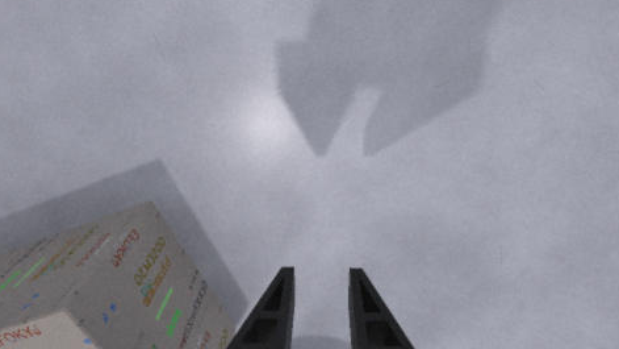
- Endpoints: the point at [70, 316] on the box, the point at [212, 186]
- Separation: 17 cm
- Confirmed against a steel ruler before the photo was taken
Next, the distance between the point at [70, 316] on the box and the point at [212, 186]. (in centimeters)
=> 17 cm
